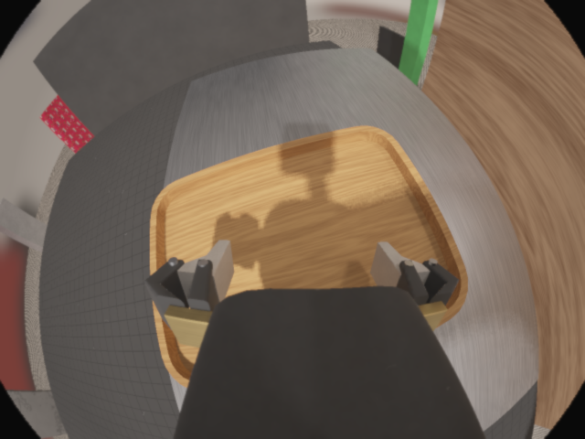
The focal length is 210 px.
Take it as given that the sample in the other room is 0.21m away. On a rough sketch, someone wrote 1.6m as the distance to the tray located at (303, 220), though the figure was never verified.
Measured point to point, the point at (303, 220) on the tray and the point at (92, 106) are 0.65m apart.
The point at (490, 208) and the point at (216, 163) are 0.26m apart.
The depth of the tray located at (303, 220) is 0.14m.
